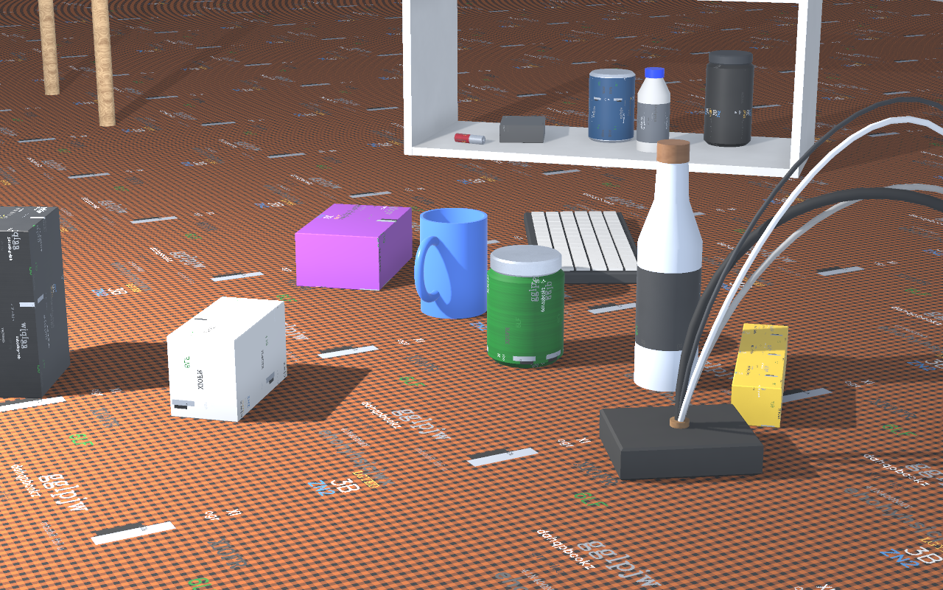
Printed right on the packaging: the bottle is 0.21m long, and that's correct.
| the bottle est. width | 0.05m. |
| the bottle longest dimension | 0.21m. |
